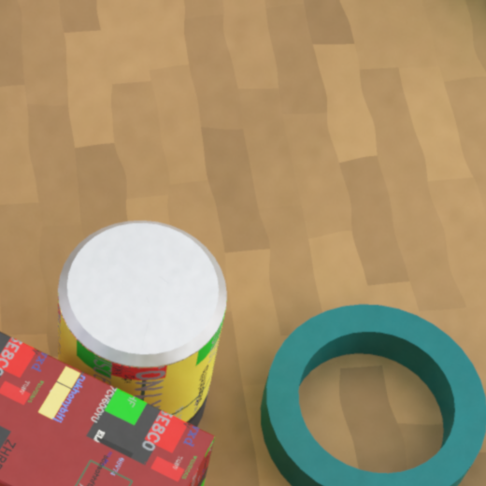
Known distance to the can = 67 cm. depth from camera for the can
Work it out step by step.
Distance ≈ 67.0 cm (your figure)
So the depth is 67.0 cm.
